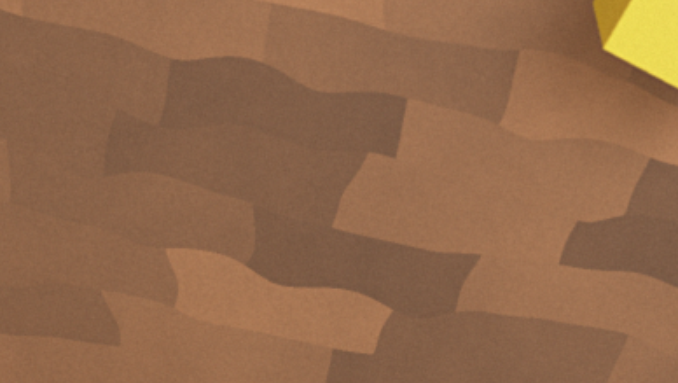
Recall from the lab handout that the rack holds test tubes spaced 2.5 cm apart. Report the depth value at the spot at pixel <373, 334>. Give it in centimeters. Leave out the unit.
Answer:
22
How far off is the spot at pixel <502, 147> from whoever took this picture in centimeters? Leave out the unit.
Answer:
20
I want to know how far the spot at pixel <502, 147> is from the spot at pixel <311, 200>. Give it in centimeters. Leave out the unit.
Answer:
3
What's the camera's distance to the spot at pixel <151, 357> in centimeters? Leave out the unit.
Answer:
22
